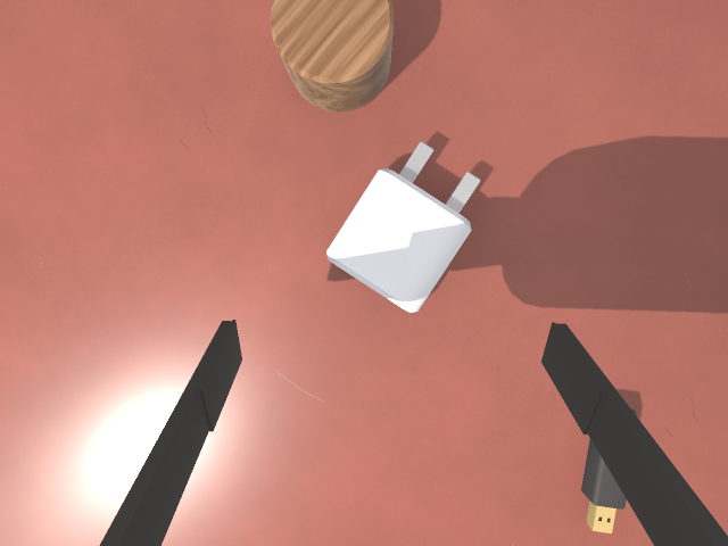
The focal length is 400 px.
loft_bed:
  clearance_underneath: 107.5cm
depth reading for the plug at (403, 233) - 15.2cm
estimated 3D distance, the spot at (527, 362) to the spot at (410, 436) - 6cm
